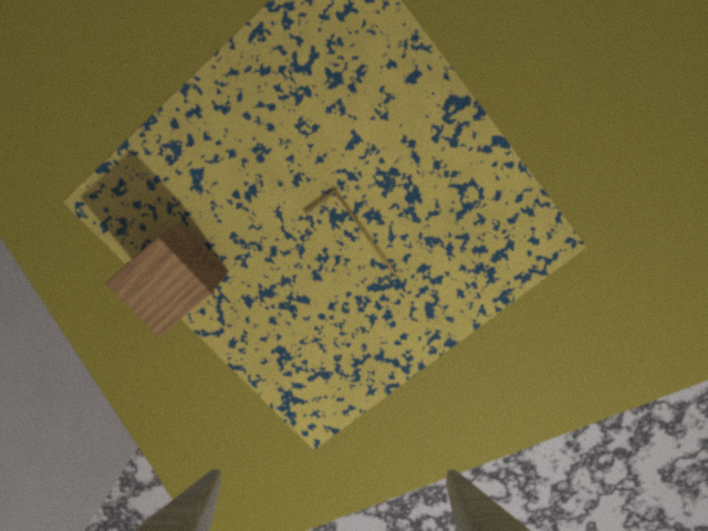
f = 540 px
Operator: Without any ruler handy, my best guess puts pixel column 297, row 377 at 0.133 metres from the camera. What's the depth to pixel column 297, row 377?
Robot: 0.467 metres
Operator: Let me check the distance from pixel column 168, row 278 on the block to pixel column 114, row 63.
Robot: 0.164 metres
